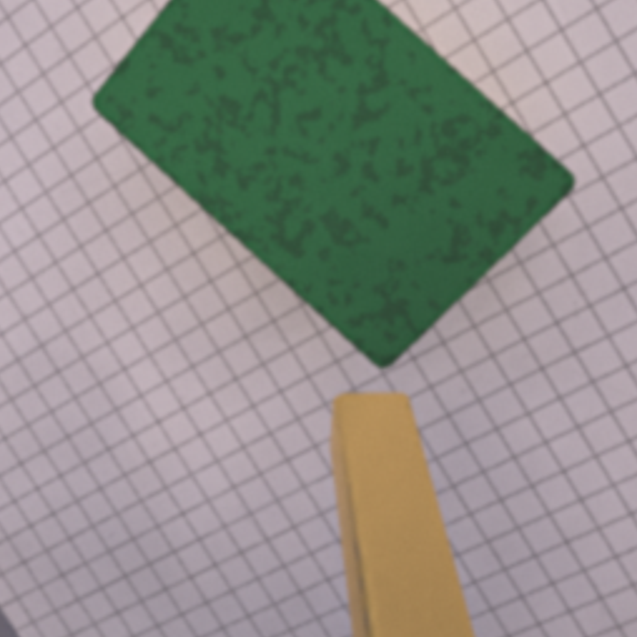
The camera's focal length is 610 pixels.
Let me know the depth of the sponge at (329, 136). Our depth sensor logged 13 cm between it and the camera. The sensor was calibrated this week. 13 cm
